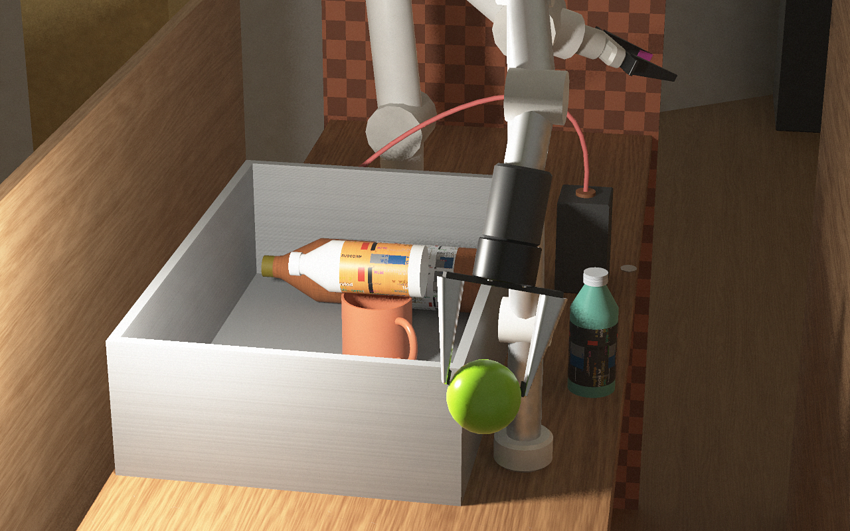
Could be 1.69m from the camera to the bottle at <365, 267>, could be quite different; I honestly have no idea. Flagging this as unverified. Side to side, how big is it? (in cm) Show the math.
Distance from the camera ≈ 229.7 cm
Edges: (357, 293), (360, 242)
Apparent size = √((360 - 357)² + (293 - 242)²) = 51 px
Focal length ≈ 1840 px
True size = distance from the camera · apparent size / focal length = 229.7 · 51 / 1840 = 6.4 cm
